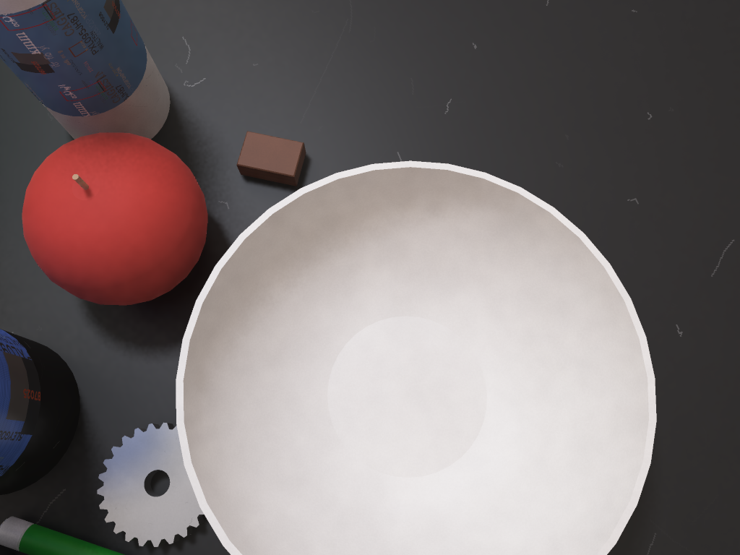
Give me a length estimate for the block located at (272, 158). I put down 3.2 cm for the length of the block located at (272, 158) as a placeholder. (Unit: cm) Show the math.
Depth ≈ 34.2 cm
Edges: (240, 152), (302, 165)
Size in pixels = √((302 - 240)² + (165 - 152)²) = 63 px
Focal length ≈ 640 px
Actual size = depth × size in pixels / focal length = 34.2 × 63 / 640 = 3.4 cm
